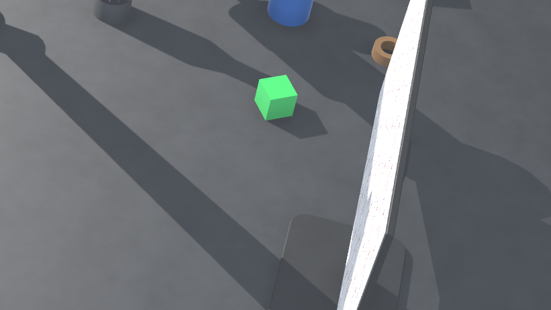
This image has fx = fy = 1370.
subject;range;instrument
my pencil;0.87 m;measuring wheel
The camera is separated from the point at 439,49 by 2.26 m.
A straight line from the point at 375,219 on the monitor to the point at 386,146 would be 0.14 m long.
